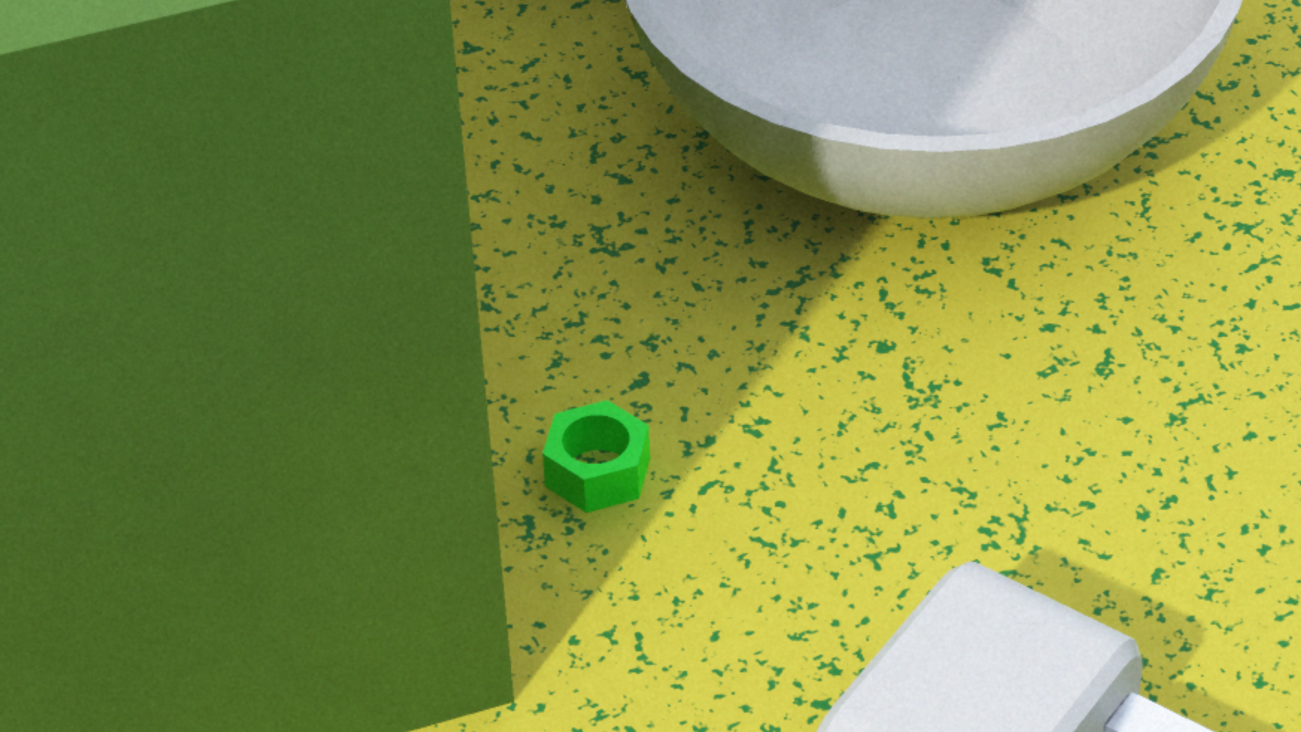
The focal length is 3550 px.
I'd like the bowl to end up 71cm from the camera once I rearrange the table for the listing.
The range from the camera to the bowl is 53cm.
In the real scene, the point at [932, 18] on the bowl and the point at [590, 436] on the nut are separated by 10cm, point to point.
